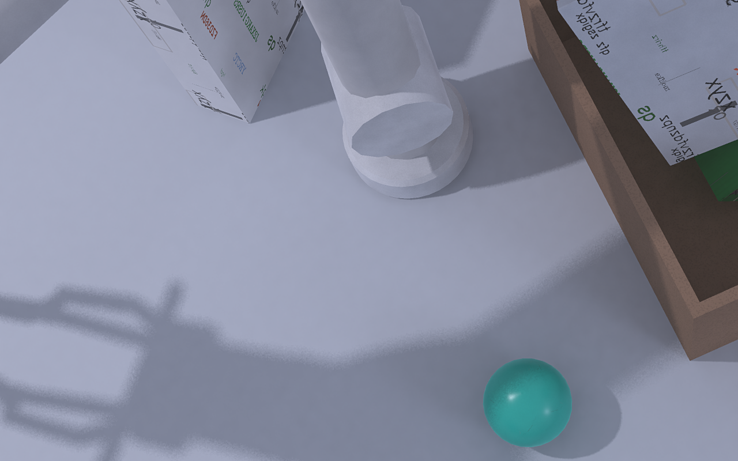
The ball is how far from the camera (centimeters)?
Estimated at 100.9 centimetres.
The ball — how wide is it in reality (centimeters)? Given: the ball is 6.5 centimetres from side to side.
6.5 centimetres
